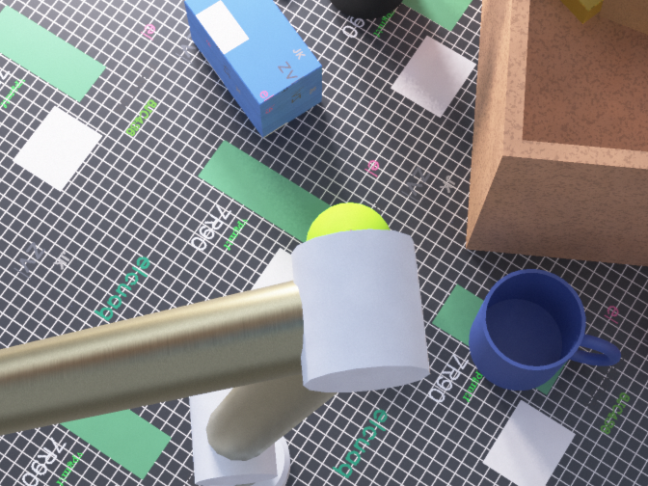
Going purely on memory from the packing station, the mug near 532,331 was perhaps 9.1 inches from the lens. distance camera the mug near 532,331 About 41.3 inches from the camera.
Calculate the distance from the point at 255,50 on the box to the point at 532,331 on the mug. 12.8 inches or so.
